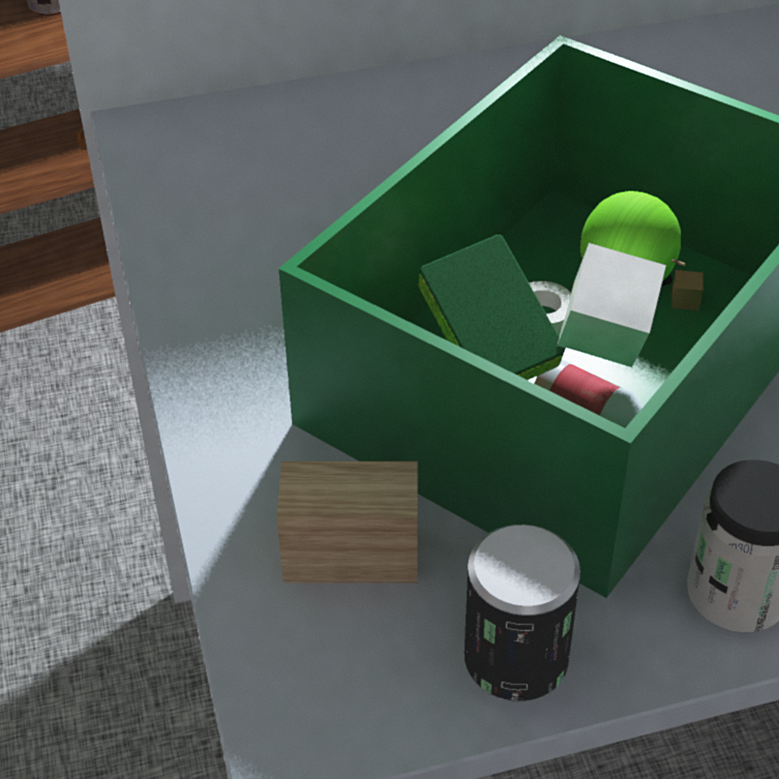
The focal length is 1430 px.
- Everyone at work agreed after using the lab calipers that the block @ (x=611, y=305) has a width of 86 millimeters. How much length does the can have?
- approximately 175 millimeters
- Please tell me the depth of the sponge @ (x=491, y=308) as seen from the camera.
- approximately 1536 millimeters
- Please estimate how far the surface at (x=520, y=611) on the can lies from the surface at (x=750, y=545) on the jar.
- approximately 238 millimeters
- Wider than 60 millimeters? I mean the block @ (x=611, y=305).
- yes
